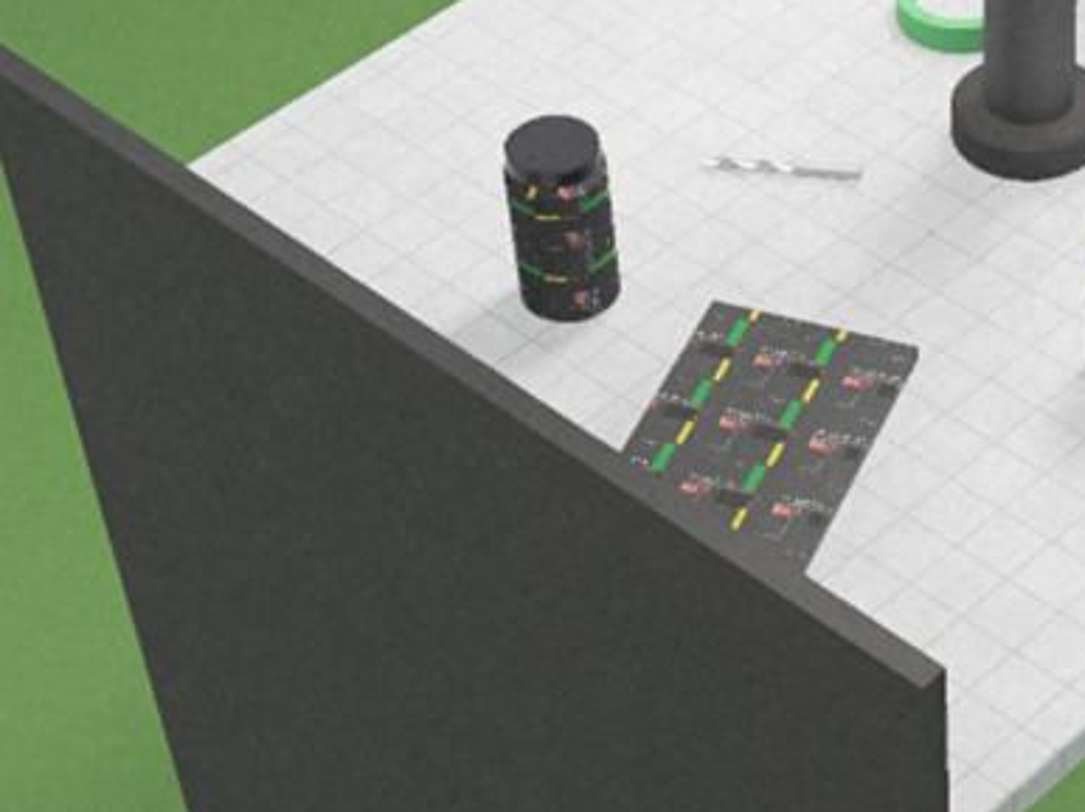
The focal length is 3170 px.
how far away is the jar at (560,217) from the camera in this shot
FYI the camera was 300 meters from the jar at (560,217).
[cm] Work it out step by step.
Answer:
300 meters can't be right, so I'll go by the picture.
Physical span ≈ 6.6 cm
Edge pixels: (511, 224), (611, 212)
Span in pixels = sqrt((611 - 511)^2 + (224 - 212)^2) = 101 px
Distance = focal length * physical span / span in pixels = 3170 * 6.6 / 101 = 207.1 cm
